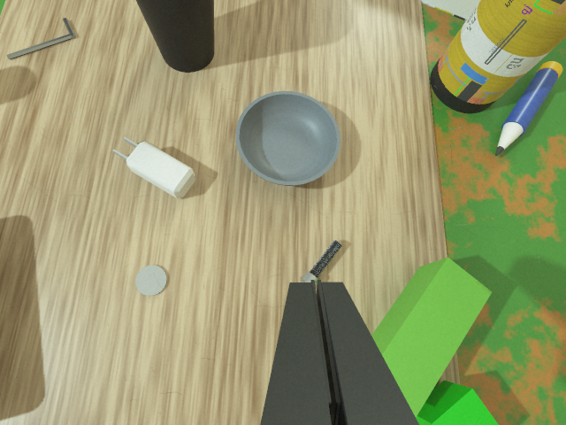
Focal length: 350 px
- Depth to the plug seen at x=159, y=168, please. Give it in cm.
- 26.3 centimetres
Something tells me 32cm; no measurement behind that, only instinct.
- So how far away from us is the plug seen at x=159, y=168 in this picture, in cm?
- 26.3 centimetres
